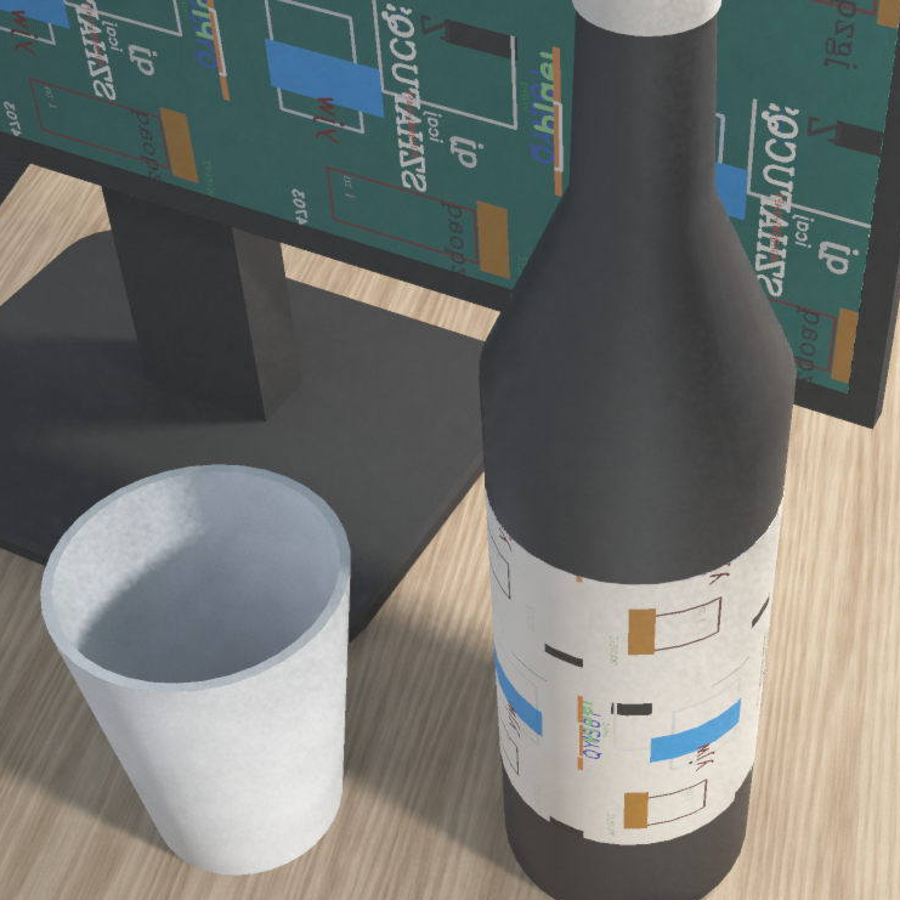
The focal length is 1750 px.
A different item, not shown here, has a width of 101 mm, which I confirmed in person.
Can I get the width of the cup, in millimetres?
~78 mm
